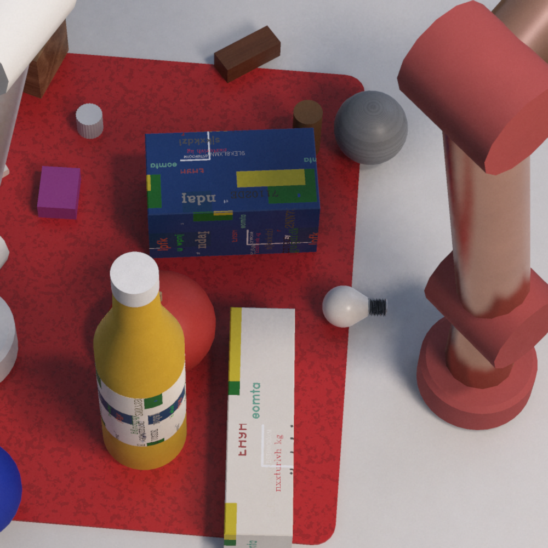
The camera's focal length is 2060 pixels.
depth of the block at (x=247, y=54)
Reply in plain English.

162 cm, roughly.

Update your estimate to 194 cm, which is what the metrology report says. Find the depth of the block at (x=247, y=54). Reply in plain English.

The stated value is 194 cm.

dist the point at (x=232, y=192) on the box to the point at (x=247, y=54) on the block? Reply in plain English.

Straight line: 20 cm.

